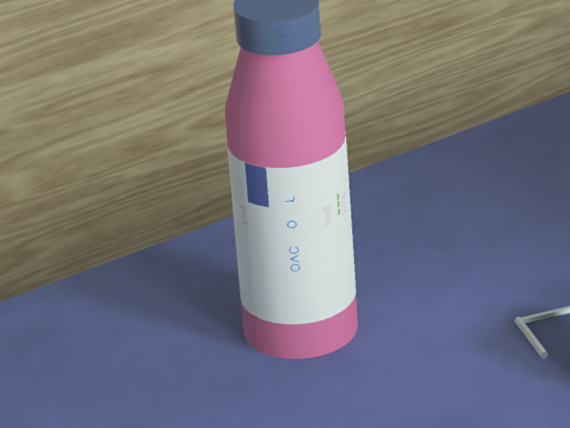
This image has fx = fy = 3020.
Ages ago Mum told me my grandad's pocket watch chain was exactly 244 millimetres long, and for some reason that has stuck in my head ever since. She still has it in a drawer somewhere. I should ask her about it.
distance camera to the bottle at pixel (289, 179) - 1067 millimetres
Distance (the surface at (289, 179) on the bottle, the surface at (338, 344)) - 75 millimetres
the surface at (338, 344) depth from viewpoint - 1108 millimetres
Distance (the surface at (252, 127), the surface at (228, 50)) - 519 millimetres
